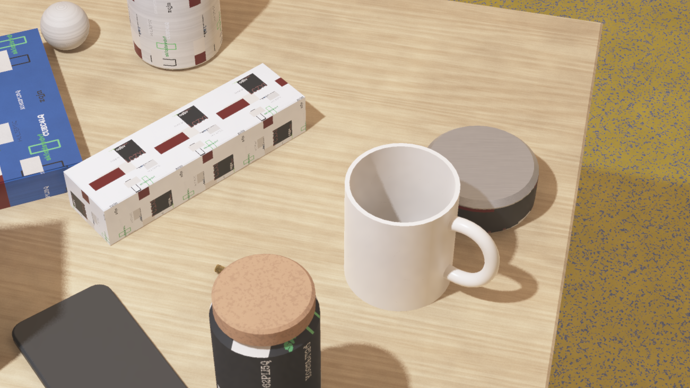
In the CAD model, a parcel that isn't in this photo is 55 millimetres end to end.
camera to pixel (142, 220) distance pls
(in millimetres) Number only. 950
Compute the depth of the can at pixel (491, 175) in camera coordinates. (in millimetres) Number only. 944
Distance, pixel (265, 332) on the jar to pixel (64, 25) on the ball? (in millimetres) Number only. 435
